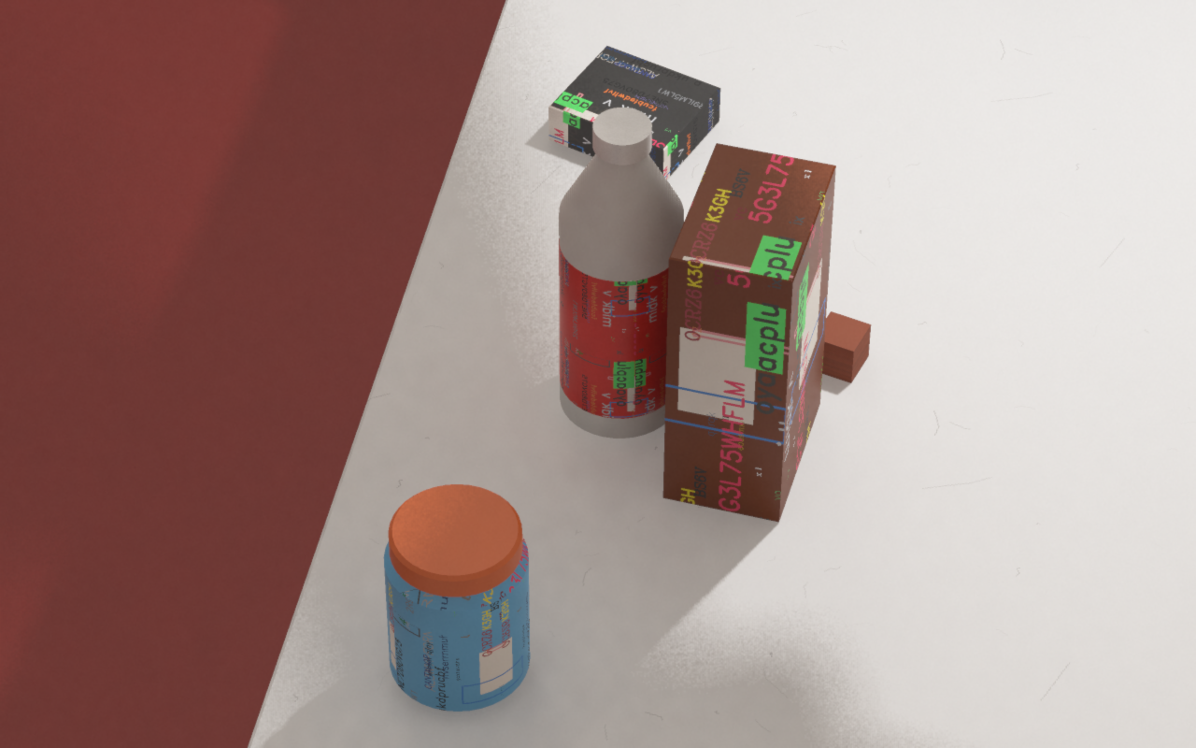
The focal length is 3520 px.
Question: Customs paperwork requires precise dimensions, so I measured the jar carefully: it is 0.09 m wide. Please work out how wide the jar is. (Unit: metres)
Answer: 0.09

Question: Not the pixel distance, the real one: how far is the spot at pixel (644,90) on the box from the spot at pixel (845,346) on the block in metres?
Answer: 0.31

